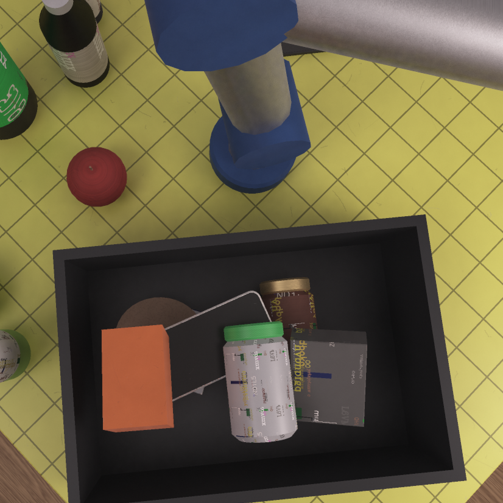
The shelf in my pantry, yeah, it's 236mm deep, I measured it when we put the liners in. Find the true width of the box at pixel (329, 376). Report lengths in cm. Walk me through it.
Depth ≈ 56.0 cm
Edges: (292, 375), (365, 378)
Size in the image = √((365 - 292)² + (378 - 375)²) = 73 px
Focal length ≈ 560 px
Real size = depth × size in the image / focal length = 56.0 × 73 / 560 = 7.3 cm
